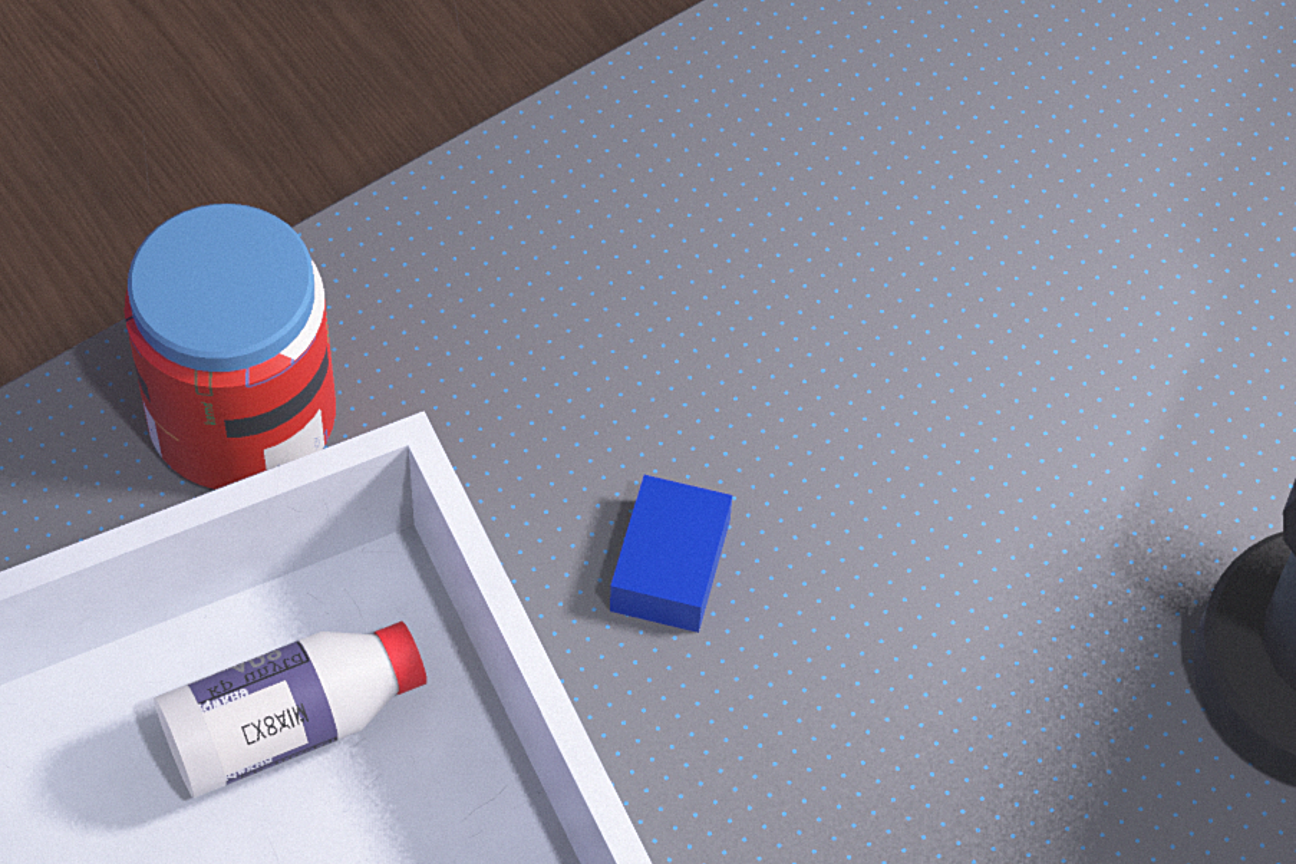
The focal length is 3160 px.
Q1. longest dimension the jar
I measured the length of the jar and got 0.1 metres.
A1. 0.1 metres

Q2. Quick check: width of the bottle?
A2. 0.04 metres

